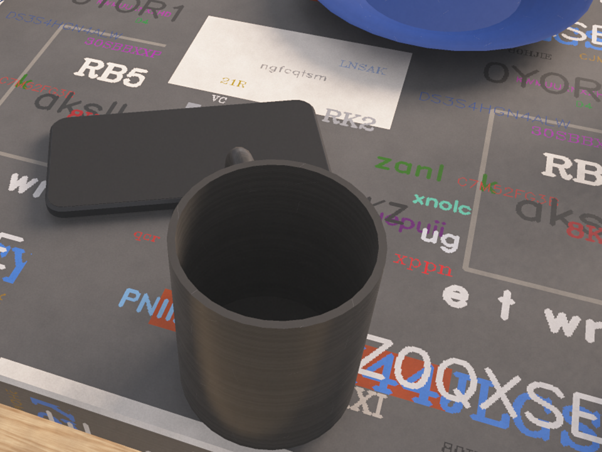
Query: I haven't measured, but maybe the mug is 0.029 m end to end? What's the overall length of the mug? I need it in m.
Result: Around 0.12 m, longest side.
